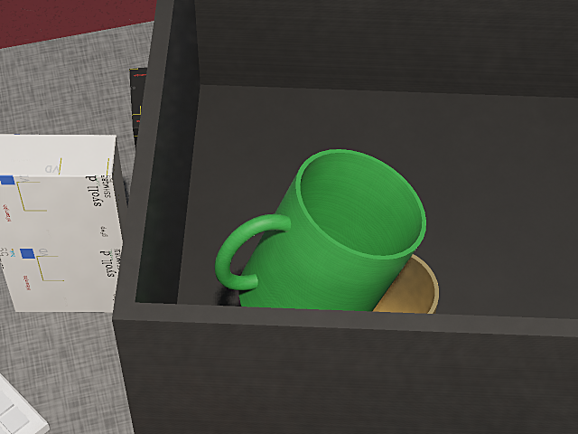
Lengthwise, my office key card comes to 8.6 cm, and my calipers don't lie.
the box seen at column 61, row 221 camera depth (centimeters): 91.5
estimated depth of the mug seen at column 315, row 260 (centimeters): 78.5
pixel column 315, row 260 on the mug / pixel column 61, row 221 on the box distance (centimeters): 22.6
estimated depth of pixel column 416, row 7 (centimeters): 107.1
